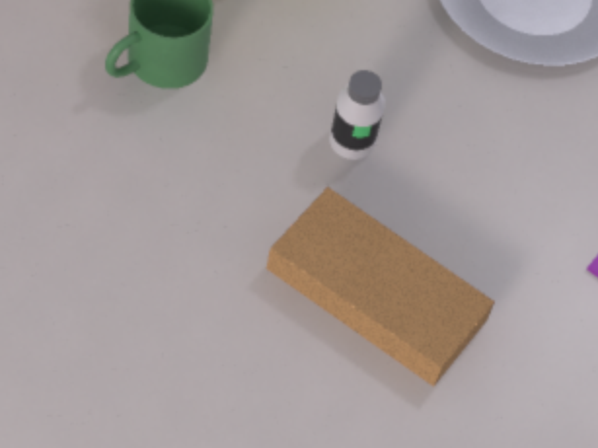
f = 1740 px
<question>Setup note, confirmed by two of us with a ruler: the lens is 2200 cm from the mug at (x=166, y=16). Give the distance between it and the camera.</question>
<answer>It looks closer to 169 cm, so I'd double-check that 2200 cm.</answer>
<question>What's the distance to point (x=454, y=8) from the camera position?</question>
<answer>Approx. 174 cm</answer>
